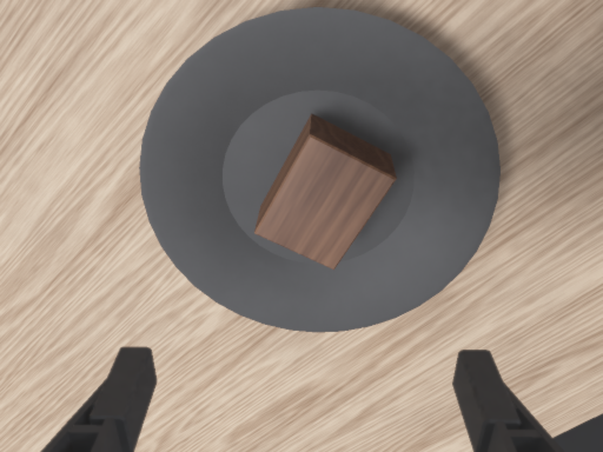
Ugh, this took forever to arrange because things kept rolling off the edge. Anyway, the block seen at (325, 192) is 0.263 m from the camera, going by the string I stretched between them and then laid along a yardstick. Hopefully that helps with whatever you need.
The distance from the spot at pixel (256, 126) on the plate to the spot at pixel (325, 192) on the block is 0.054 m.
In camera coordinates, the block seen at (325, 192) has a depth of 0.263 m.
